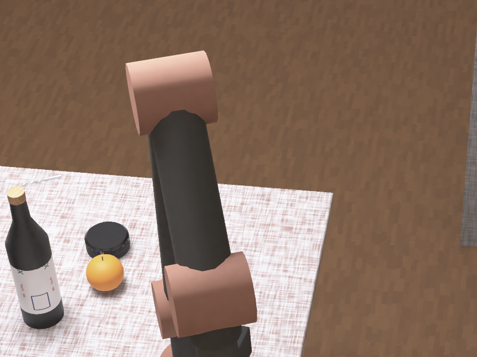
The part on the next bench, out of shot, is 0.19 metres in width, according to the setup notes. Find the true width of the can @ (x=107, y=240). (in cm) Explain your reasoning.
Distance from the camera ~ 257.9 cm
Edge pixels: (84, 240), (129, 240)
Apparent size = 129 - 84 = 45 px
Focal length ~ 1340 px
Real size = distance from the camera * apparent size / focal length = 257.9 * 45 / 1340 = 8.7 cm
